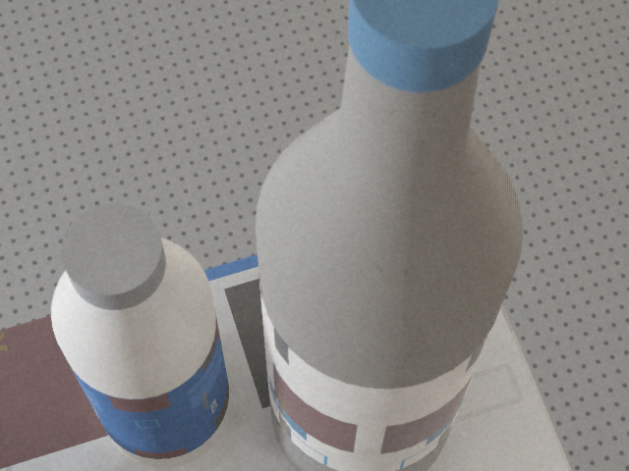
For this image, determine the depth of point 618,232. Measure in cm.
157.7 centimetres.
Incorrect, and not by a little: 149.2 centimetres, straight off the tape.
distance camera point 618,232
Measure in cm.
149.2 centimetres.
